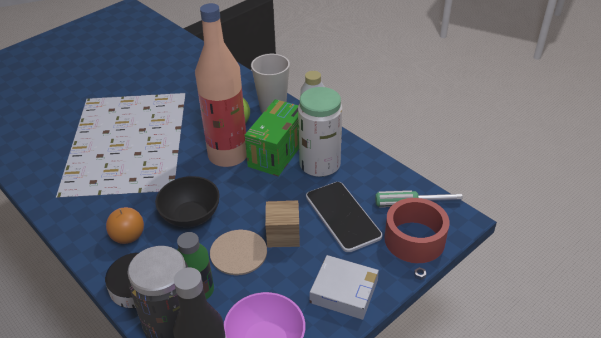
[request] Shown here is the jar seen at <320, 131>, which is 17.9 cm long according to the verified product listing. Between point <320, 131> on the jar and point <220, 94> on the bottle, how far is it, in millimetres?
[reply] 201
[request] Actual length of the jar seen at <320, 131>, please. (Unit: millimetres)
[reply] 179
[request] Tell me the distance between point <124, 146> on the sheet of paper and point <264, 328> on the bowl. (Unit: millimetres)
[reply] 567
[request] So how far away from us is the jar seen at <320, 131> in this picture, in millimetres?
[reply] 1192
